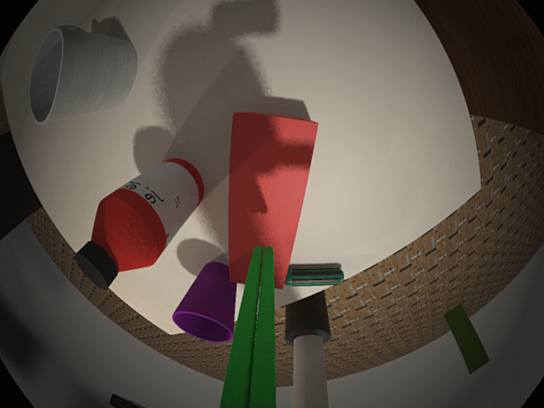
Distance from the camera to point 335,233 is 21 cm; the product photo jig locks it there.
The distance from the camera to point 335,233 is 21 cm.
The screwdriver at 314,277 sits 22 cm from the camera.
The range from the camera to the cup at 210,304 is 17.7 cm.
